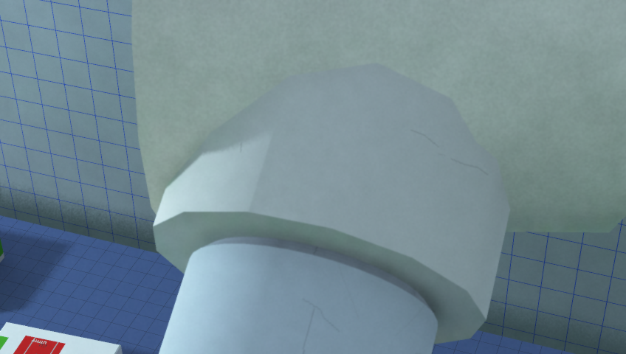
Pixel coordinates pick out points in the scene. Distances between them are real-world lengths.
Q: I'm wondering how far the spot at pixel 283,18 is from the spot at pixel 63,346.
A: Around 613 mm
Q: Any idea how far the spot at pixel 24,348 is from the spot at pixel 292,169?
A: Around 619 mm
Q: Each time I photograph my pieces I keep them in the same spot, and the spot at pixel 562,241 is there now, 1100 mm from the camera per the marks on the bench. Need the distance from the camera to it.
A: 1100 mm
